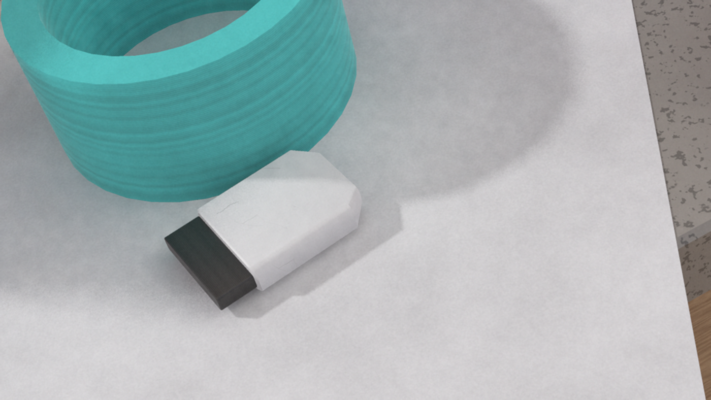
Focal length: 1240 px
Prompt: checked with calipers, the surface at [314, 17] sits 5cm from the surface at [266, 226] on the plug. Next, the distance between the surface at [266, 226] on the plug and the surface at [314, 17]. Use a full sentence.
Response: Between the surface at [266, 226] on the plug and the surface at [314, 17], the distance is 5cm.

